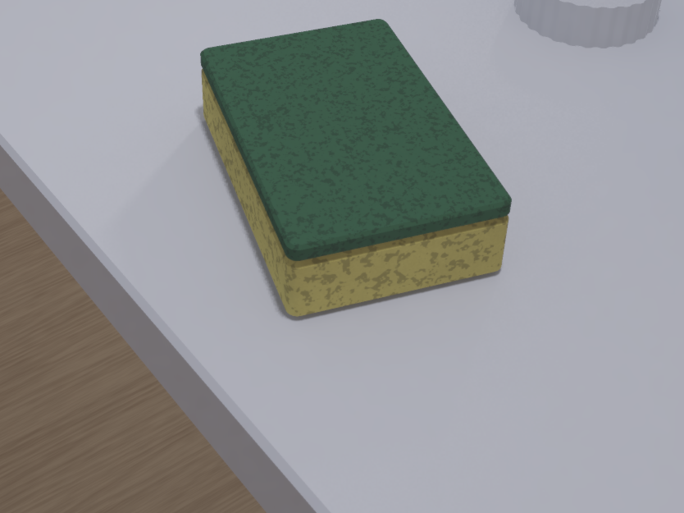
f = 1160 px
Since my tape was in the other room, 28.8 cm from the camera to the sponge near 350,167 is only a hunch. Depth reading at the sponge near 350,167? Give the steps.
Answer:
Real span ≈ 7.4 cm
Edge pixels: (234, 186), (465, 133)
Span in pixels = √((465 − 234)² + (186 − 133)²) = 237 px
Distance = focal length × real span / span in pixels = 1160 × 7.4 / 237 = 36.2 cm
